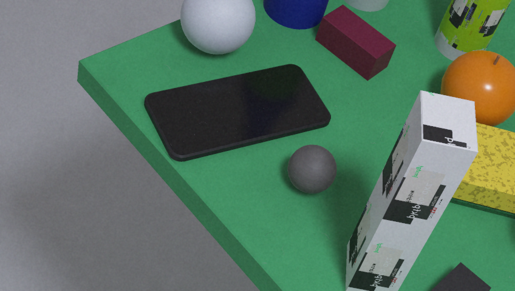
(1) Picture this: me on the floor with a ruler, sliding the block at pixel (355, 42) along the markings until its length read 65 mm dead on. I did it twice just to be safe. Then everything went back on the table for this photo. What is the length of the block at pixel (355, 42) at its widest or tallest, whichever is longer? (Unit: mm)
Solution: It's 65 mm long.
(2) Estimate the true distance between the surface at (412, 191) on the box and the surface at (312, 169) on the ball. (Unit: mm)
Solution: Straight line: 120 mm.
